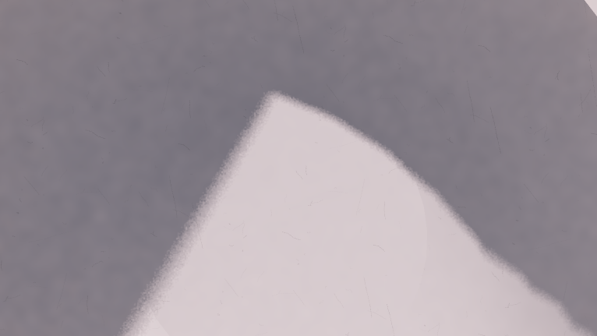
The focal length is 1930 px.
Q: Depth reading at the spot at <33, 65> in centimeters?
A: about 48.5 centimeters
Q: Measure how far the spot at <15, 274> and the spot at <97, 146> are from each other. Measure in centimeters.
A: about 3.9 centimeters
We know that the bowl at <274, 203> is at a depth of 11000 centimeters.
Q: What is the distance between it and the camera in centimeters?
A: I think there's been a mix-up: it looks like 50.1 centimeters, not 11000 centimeters.
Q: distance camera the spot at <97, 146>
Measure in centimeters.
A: about 50 centimeters
